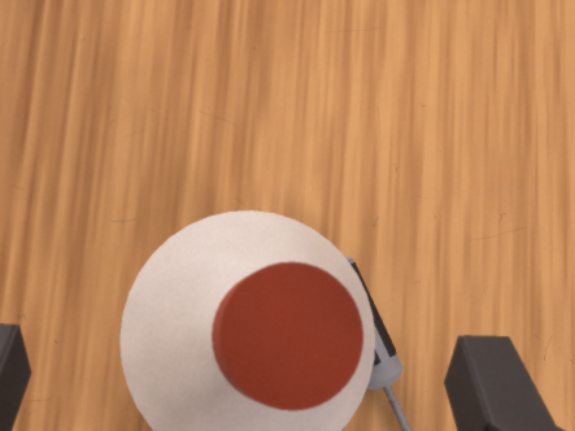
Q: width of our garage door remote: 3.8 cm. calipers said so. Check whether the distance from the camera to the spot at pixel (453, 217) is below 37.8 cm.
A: yes
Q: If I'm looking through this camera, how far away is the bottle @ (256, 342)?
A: 13.4 cm
